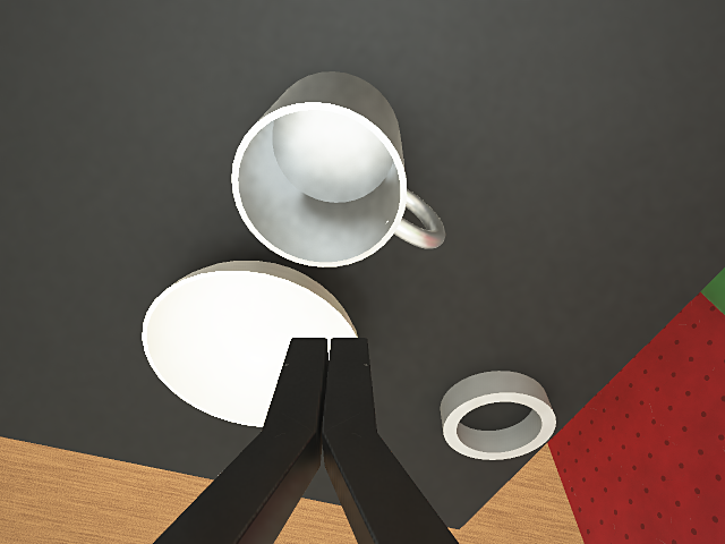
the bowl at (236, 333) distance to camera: 35 centimeters
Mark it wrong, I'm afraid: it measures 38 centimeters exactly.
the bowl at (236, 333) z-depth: 38 centimeters
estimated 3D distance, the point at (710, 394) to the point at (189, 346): 63 centimeters
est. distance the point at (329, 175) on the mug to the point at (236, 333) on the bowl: 18 centimeters
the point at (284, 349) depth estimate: 39 centimeters
